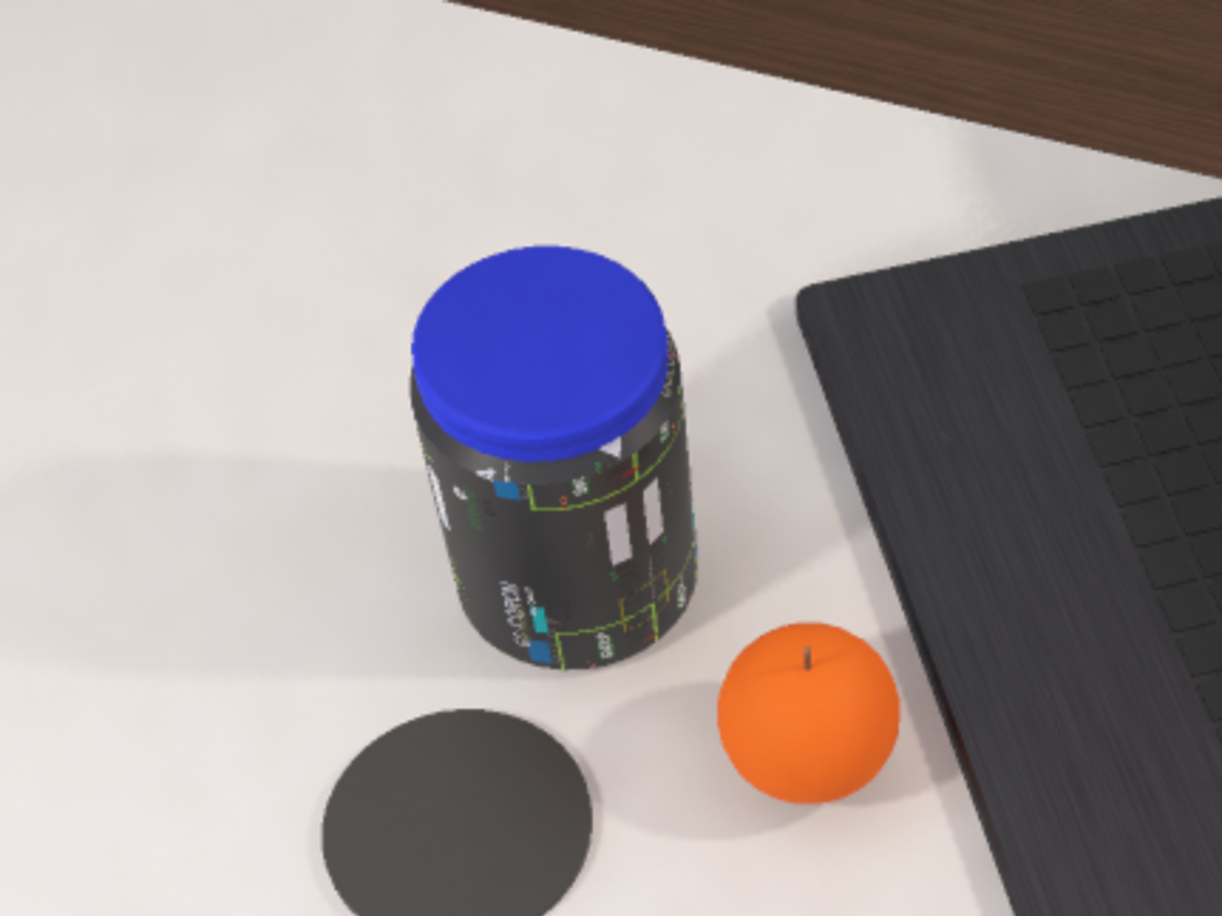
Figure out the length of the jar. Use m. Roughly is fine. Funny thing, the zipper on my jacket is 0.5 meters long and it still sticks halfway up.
0.15
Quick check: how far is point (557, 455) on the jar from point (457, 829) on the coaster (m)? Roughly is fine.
0.14
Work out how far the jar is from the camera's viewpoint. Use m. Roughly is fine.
0.71
